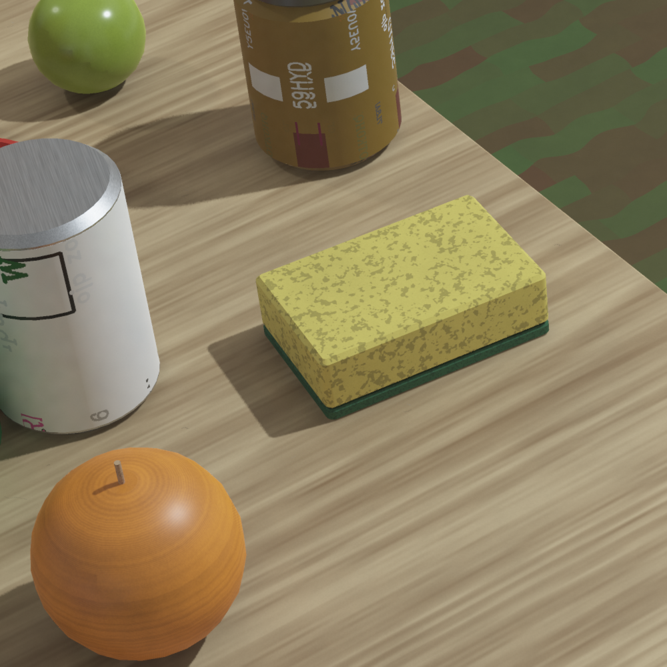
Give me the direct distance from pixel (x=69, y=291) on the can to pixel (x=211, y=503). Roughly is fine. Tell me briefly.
Roughly 5 inches.
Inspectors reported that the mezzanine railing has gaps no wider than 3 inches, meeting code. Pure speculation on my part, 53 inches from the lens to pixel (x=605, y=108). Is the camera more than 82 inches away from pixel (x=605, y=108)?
Yes.
